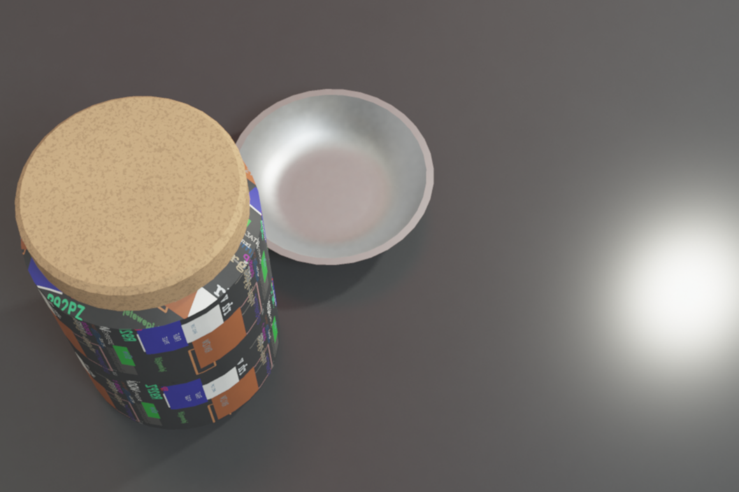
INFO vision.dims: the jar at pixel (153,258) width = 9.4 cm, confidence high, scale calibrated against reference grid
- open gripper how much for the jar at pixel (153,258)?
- 9.4 cm, as you mentioned.
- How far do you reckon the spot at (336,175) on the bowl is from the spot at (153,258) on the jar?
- 20.4 cm
